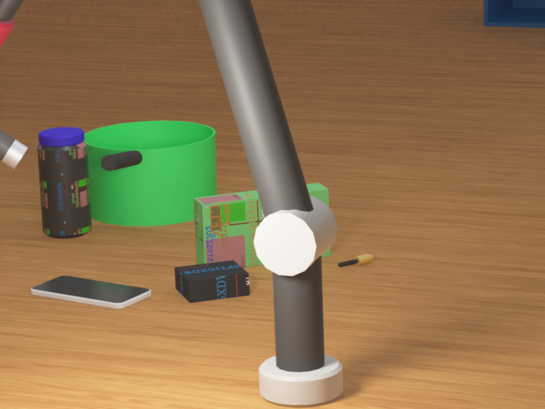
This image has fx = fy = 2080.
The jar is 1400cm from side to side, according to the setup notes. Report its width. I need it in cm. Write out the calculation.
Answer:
1400cm can't be right, so I'll go by the picture.
Depth ≈ 298.6 cm
Edges: (39, 184), (88, 181)
Size in pixels = √((88 − 39)² + (184 − 181)²) = 49 px
Physical size = depth × size in pixels ÷ focal length = 298.6 × 49 ÷ 2080 = 7.0 cm
